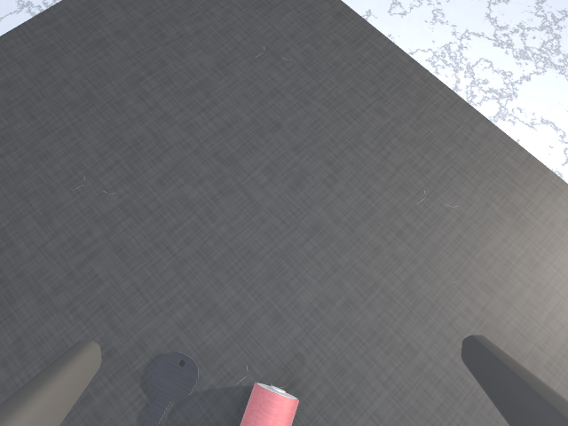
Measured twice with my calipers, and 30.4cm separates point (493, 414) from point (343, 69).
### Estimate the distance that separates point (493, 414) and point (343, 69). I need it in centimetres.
30.4 cm

